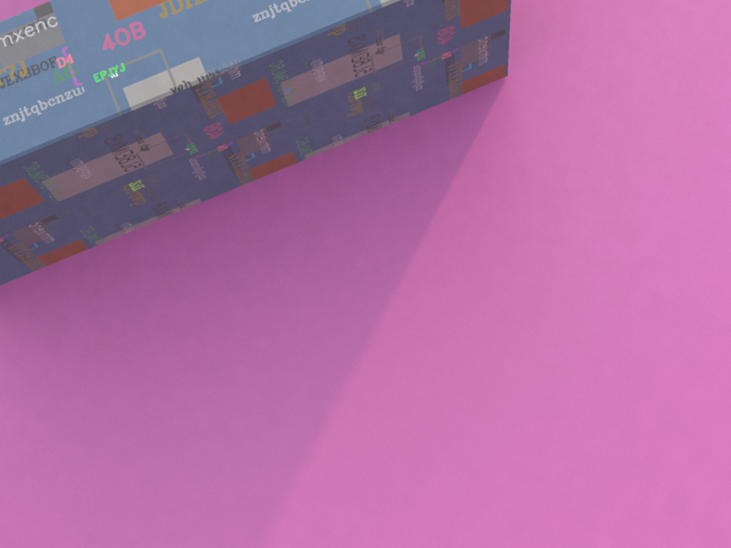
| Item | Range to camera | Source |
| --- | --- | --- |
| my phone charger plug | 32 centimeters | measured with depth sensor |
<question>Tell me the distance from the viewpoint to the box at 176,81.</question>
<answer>~45.6 centimeters</answer>
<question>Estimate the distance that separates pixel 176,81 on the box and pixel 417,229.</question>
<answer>~11.5 centimeters</answer>
